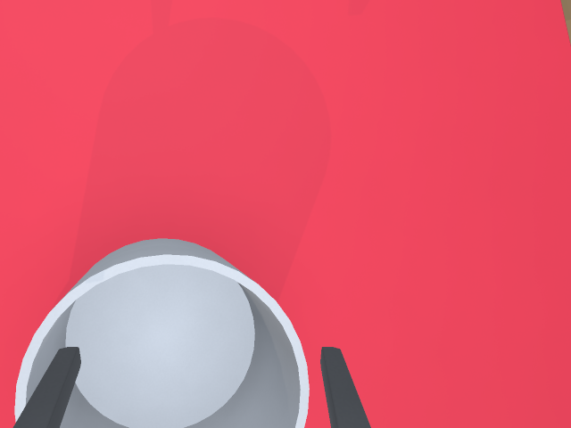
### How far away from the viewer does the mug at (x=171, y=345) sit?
Somewhere near 26.3 centimetres.

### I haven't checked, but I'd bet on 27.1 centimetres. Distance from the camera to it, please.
The mug at (x=171, y=345) sits about 26.3 centimetres away.

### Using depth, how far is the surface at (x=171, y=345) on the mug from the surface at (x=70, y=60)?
Approximately 13.5 centimetres.

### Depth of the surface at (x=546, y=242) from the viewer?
31 centimetres, roughly.

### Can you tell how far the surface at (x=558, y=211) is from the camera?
It's 31.1 centimetres away.

